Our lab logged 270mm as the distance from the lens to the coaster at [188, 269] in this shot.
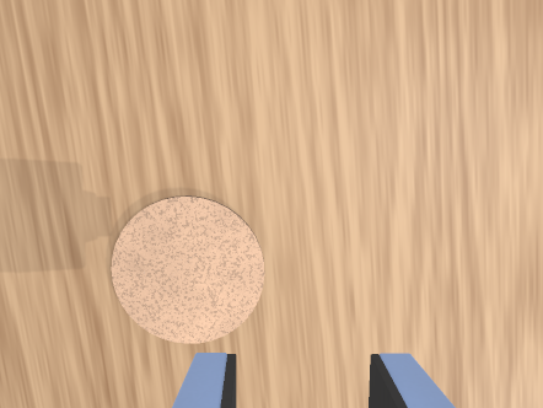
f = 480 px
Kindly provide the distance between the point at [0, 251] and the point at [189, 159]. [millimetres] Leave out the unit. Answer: 122
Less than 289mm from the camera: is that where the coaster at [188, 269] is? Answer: yes
